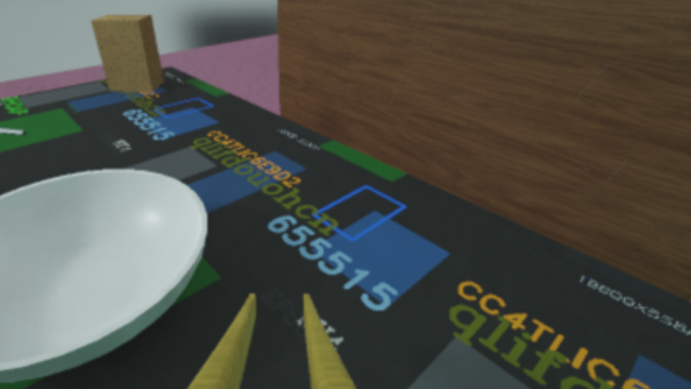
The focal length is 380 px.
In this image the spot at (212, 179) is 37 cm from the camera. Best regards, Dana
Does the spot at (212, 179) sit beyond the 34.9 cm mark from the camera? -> Yep.
